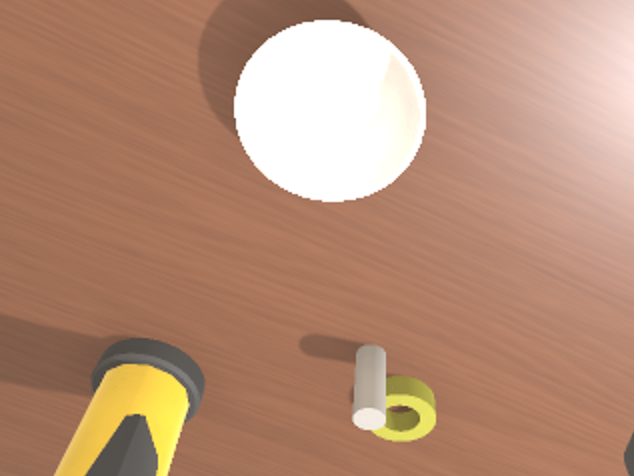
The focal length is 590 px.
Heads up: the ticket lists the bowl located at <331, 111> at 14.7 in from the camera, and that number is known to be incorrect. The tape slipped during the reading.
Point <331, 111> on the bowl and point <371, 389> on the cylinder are 7.8 in apart.
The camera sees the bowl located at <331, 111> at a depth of 13.7 in.
